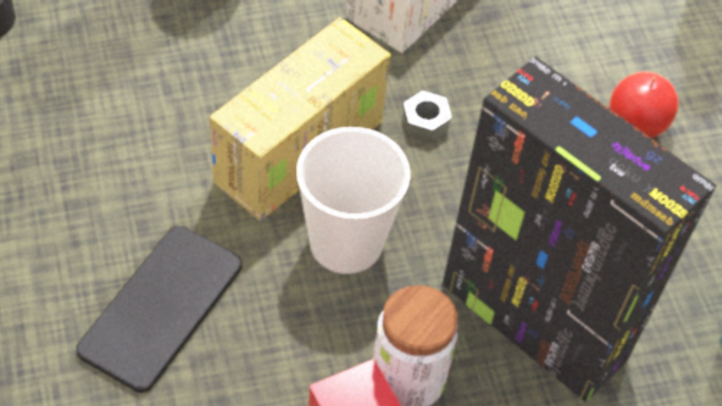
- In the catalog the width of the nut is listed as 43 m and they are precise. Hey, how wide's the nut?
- About 43 millimetres, going by the photo. Is 43 m a typo?
